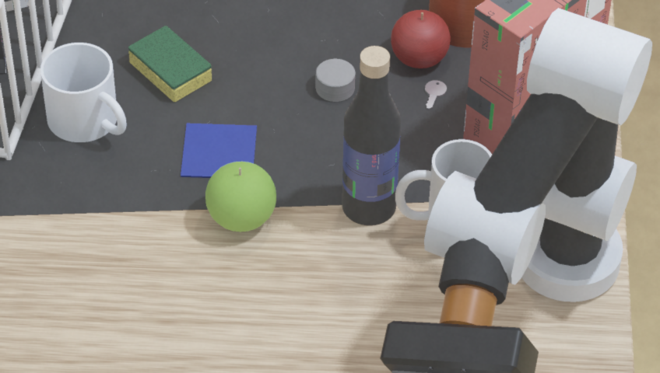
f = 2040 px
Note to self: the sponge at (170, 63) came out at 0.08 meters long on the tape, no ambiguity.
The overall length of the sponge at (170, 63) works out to 0.08 meters.
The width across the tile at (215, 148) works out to 0.07 meters.
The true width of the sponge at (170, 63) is 0.05 meters.
